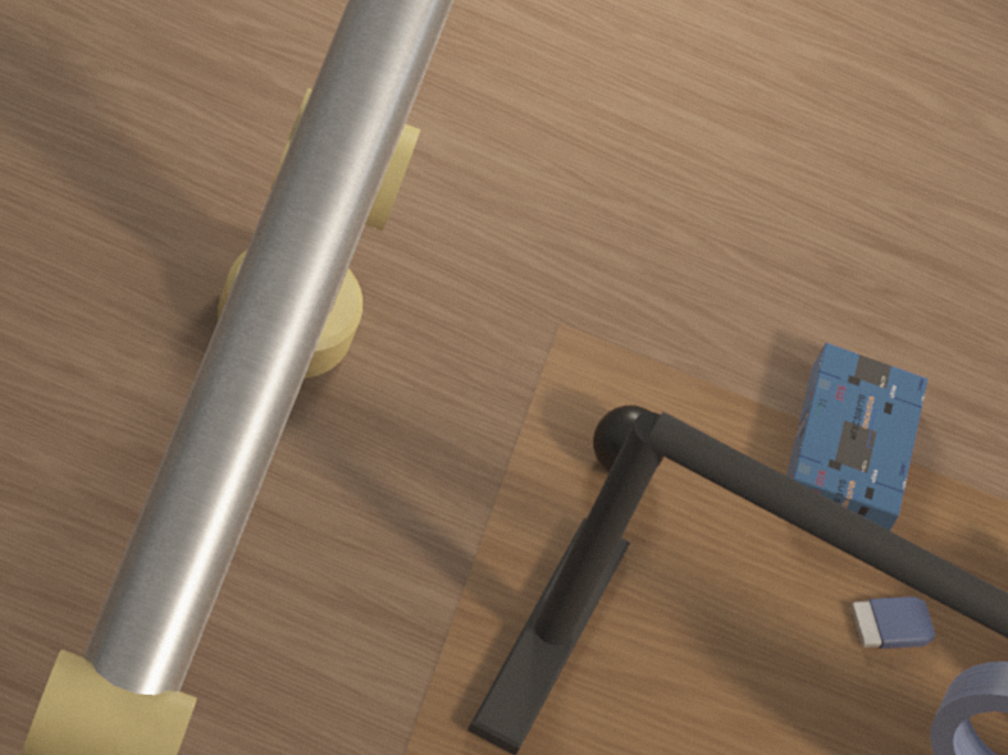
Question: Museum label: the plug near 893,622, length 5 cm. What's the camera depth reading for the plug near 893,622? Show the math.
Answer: Physical span ≈ 5.0 cm, as given
Endpoints: (855, 625), (930, 620)
Span in the image = sqrt((930 - 855)^2 + (625 - 620)^2) = 75 px
Focal length ≈ 4300 px
Depth = focal length * physical span / span in the image = 4300 * 5.0 / 75 = 286.7 cm
